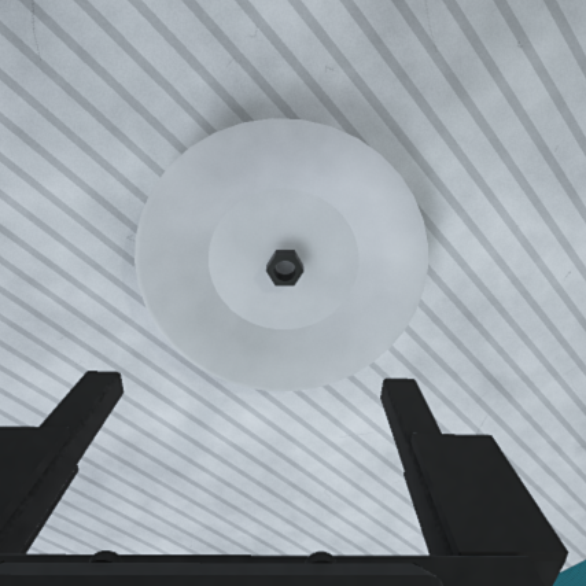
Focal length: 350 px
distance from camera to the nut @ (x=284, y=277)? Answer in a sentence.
The depth of the nut @ (x=284, y=277) is 20.8 centimeters.

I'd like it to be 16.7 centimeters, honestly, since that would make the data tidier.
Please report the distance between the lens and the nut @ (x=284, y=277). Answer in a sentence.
The depth of the nut @ (x=284, y=277) is 20.8 centimeters.

